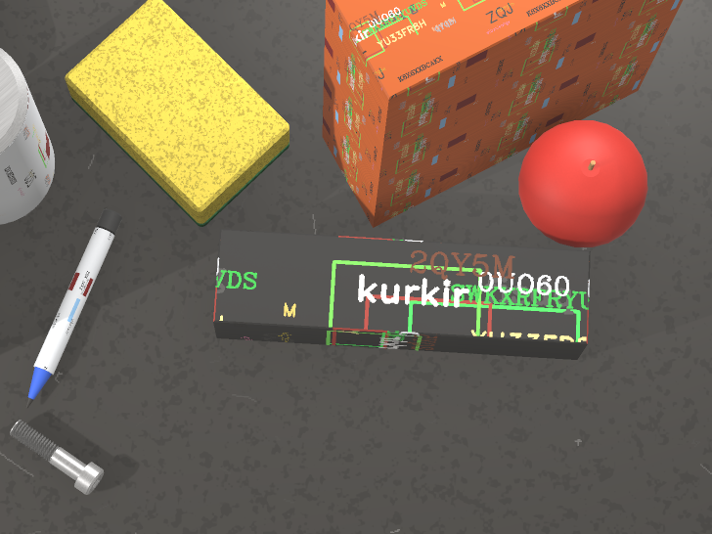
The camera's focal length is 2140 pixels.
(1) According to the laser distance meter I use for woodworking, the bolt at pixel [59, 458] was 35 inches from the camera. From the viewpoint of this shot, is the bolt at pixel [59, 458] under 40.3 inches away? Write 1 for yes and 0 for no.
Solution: 1
